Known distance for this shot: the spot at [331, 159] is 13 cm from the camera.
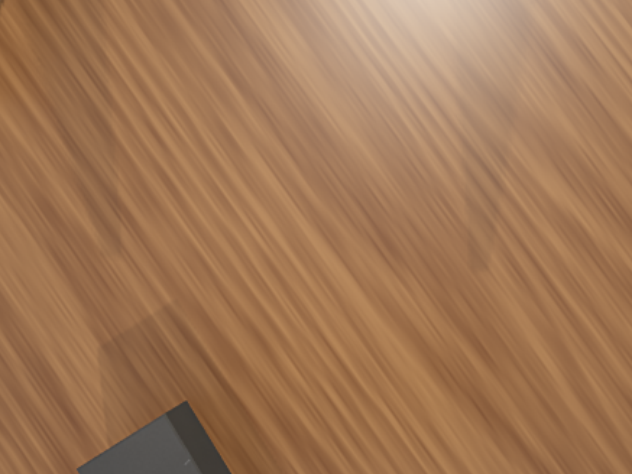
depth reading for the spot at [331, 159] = 13 cm.
